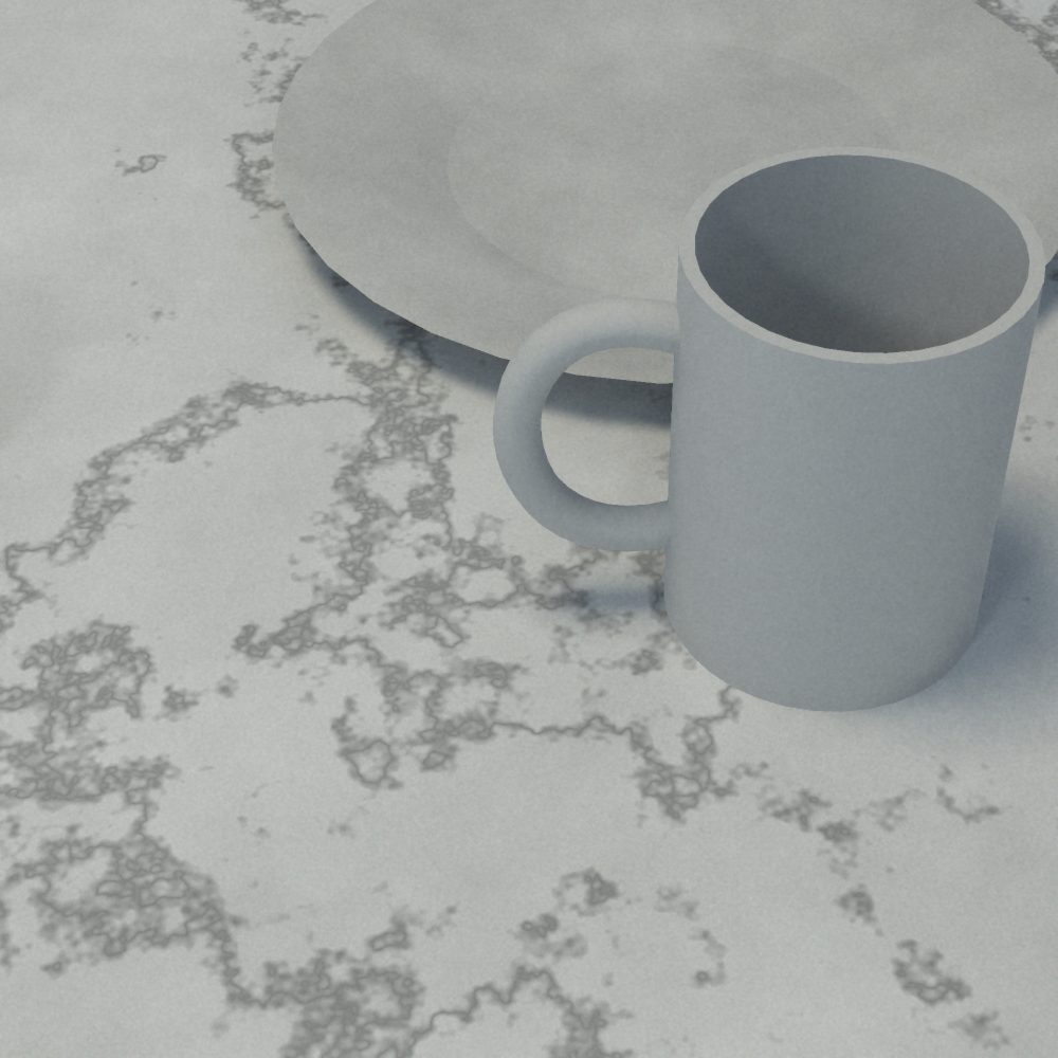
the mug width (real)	100 millimeters.
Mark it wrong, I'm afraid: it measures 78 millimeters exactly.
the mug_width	78 millimeters.
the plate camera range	454 millimeters.
